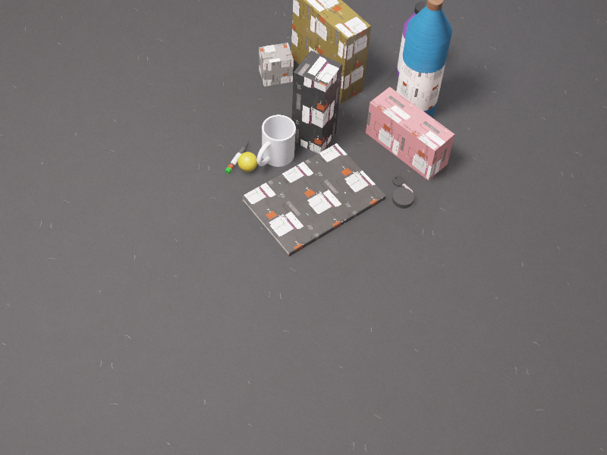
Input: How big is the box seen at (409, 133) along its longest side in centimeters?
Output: 20
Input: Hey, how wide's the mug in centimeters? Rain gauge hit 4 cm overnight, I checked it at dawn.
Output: 6
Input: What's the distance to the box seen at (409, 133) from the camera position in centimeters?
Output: 201
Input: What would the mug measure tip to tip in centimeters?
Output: 10
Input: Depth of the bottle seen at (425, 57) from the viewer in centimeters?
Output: 199
